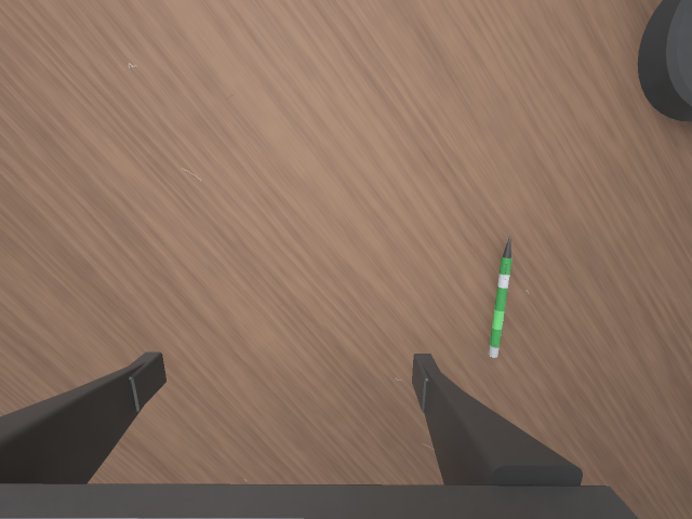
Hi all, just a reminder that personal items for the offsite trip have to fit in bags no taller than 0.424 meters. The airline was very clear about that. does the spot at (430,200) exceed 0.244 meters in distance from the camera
No.

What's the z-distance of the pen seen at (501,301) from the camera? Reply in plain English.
The camera sees the pen seen at (501,301) at a depth of 0.216 meters.

